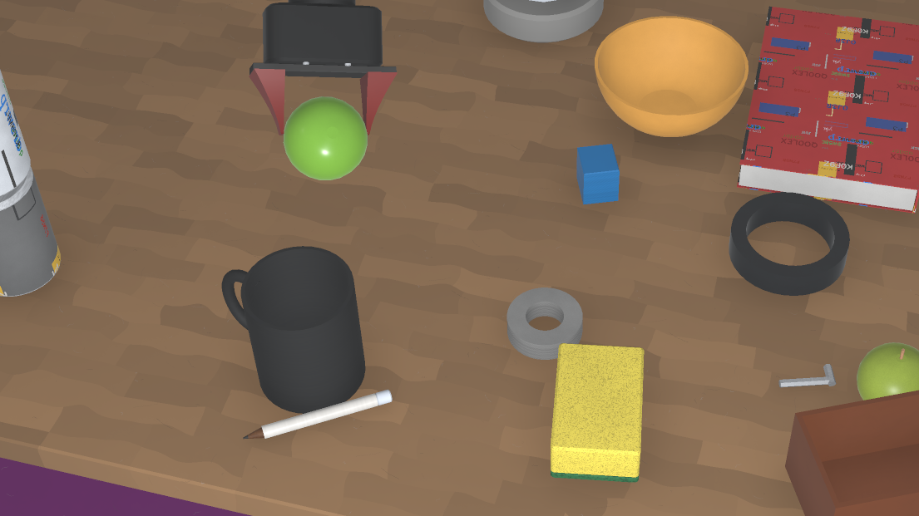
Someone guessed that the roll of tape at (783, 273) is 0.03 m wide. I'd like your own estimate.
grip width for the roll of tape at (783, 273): 0.1 m
